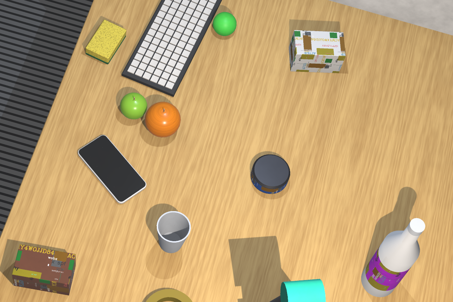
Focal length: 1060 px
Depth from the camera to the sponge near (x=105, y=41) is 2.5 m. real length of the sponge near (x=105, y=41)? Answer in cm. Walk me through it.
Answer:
Distance = 250.0 cm (given)
Endpoints: (95, 58), (116, 25)
Size in pixels = sqrt((116 - 95)**2 + (58 - 25)**2) = 39 px
Real size = distance * size in pixels / focal length = 250.0 * 39 / 1060 = 9.2 cm
